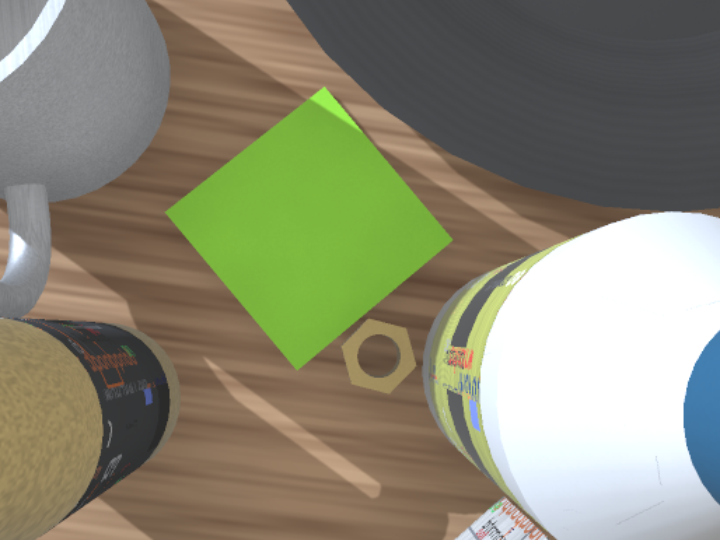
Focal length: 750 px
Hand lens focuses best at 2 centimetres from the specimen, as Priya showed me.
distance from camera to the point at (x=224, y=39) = 23 centimetres.
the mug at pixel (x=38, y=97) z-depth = 16 centimetres.
